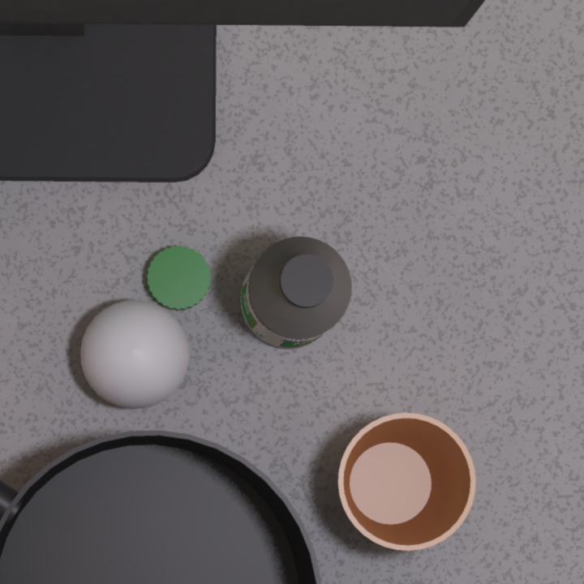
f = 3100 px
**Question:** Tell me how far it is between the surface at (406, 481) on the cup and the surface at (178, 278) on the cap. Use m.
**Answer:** The distance is about 0.19 metres.

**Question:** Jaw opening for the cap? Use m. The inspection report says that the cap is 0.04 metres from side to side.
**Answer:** 0.04 metres wide.

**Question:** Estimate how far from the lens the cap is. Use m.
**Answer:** The camera is 1.96 metres from the cap.

